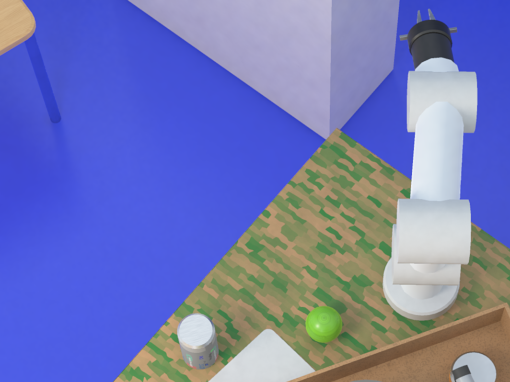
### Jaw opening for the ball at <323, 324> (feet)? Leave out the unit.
0.2

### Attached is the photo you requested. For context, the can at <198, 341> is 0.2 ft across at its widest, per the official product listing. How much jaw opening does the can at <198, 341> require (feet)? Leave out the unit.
0.2

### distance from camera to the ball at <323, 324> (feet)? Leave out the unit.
8.8

